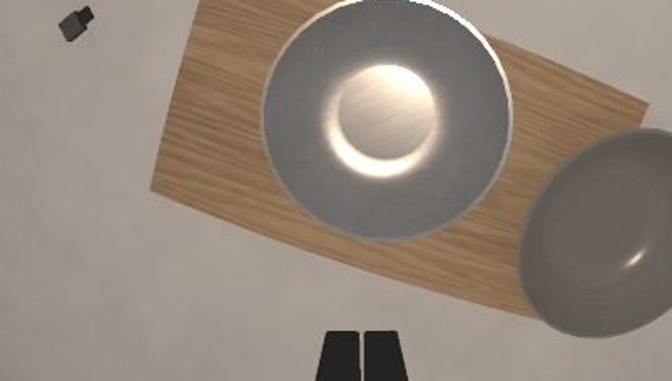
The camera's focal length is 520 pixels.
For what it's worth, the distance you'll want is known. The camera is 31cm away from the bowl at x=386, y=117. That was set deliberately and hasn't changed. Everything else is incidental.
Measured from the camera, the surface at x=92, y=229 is 36.1cm away.
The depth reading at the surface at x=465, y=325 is 36cm.
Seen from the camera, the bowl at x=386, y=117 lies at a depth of 31cm.
